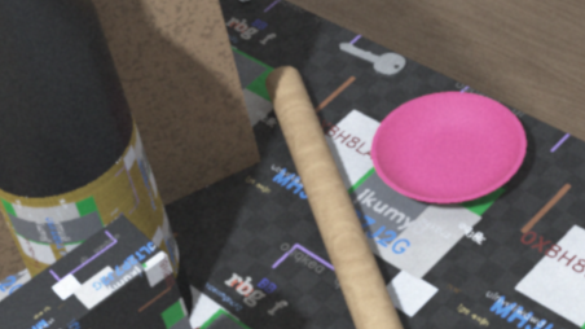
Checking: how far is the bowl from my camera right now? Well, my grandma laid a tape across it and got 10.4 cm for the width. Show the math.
True size ≈ 10.4 cm (given)
Edge pixels: (372, 147), (524, 147)
Apparent size = 524 - 372 = 152 px
Focal length ≈ 1390 px
Depth = focal length × true size / apparent size = 1390 × 10.4 / 152 = 95.1 cm
